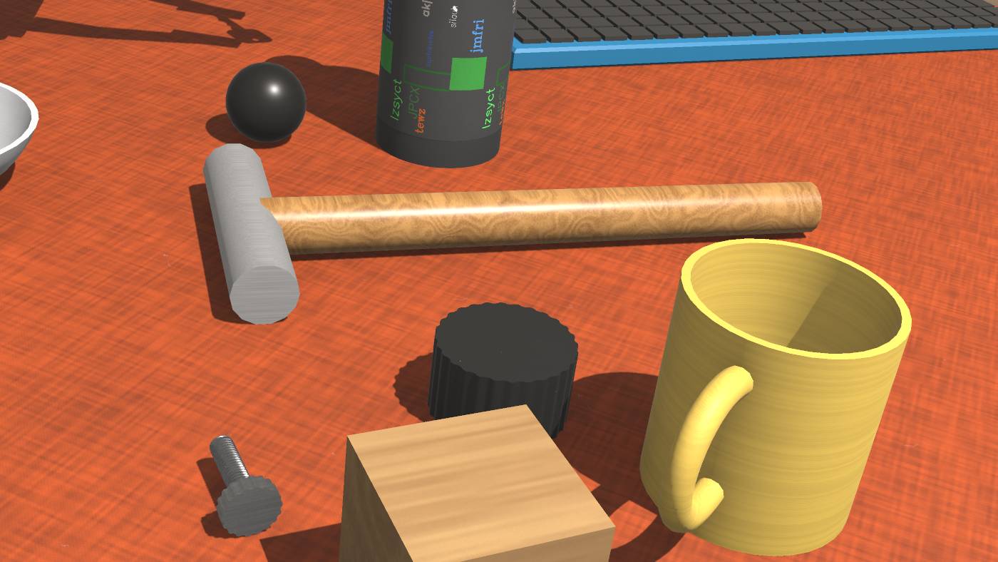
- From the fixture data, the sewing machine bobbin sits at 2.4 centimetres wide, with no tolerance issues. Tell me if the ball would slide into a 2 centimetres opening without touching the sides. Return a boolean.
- false
